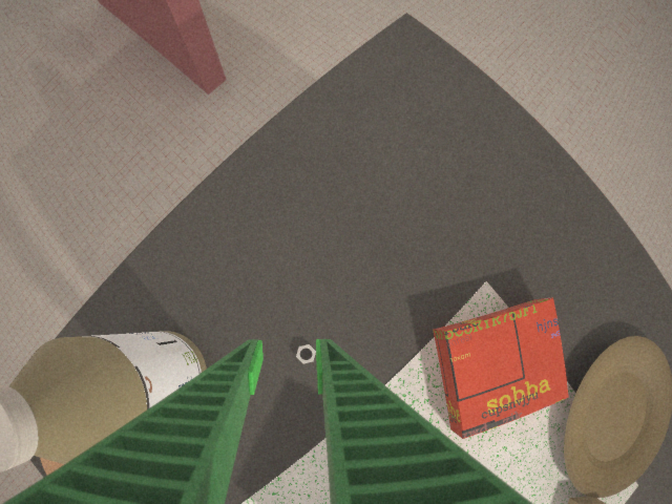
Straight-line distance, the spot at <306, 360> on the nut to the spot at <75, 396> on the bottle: 17.2 cm.
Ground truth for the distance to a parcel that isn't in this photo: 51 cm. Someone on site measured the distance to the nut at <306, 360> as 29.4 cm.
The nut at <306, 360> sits 29.4 cm from the camera.
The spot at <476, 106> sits 35 cm from the camera.
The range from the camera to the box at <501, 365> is 27.9 cm.
